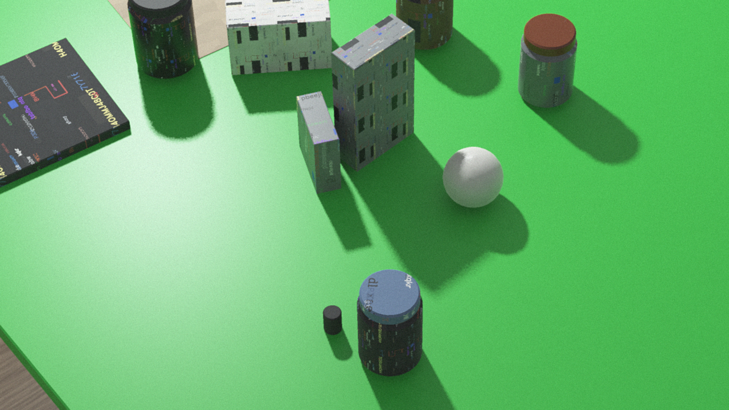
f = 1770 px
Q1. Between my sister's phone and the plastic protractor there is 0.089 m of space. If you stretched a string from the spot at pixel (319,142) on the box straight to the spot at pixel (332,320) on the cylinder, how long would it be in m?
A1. approx. 0.21 m

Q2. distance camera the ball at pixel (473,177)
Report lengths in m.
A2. approx. 1.91 m

